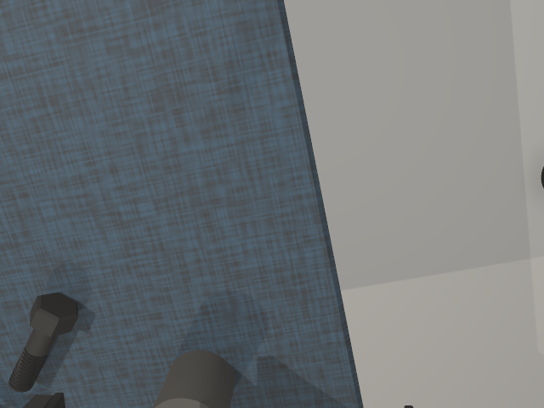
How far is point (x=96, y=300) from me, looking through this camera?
7.5 inches.
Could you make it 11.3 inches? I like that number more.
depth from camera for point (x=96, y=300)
7.5 inches.
